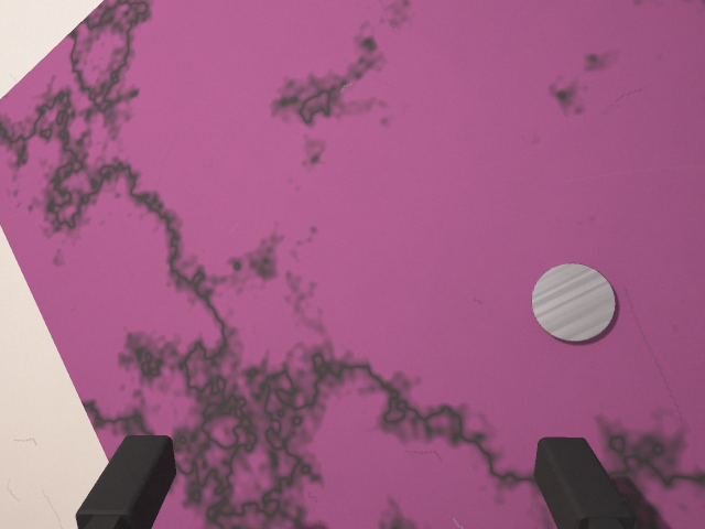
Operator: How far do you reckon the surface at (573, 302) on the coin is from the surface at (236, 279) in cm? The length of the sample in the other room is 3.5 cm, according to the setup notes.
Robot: Close to 9.6 cm.
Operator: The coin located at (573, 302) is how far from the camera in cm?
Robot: Its depth is about 13.4 cm.
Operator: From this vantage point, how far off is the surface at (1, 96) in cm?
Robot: Depth: 20.9 cm.
